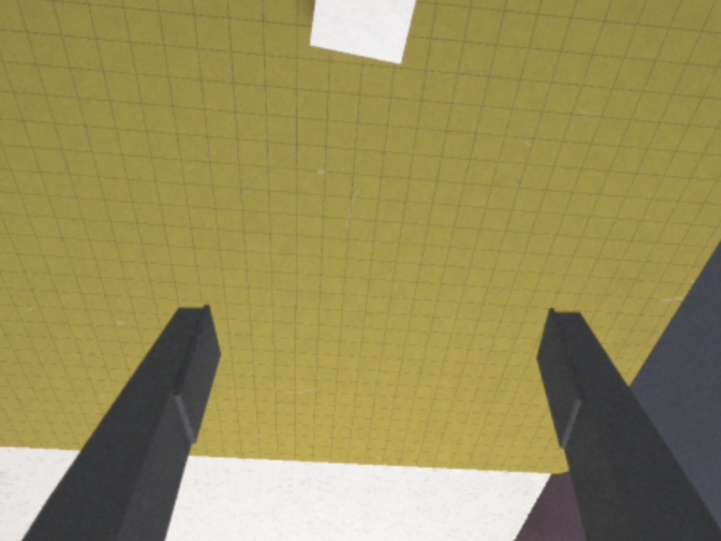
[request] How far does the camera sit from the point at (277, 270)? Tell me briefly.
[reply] Its depth is about 285 millimeters.
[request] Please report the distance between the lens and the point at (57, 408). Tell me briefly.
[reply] Approximately 364 millimeters.
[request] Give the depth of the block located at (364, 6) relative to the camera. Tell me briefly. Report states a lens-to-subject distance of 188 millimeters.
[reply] 188 millimeters.
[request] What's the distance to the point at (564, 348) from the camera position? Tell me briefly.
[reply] The camera is 126 millimeters from the point at (564, 348).
